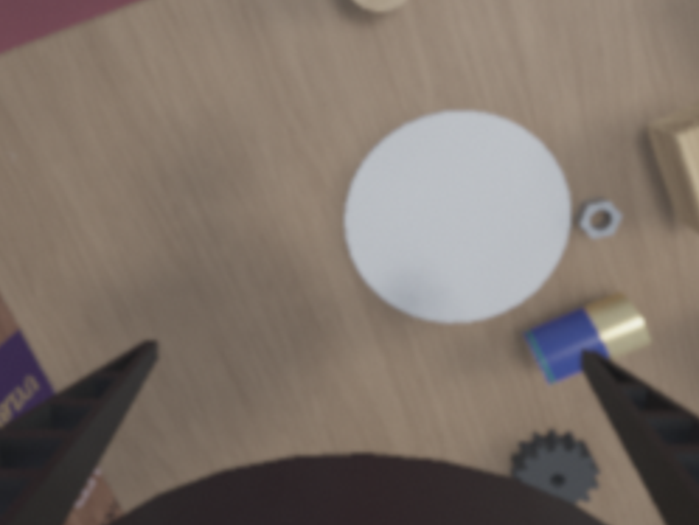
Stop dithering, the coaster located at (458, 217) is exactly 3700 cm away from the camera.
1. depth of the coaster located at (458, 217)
About 24.9 cm, going by the photo. Is 3700 cm a typo?
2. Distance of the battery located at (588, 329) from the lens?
approximately 25.1 cm
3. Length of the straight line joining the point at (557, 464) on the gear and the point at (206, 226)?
approximately 21.5 cm
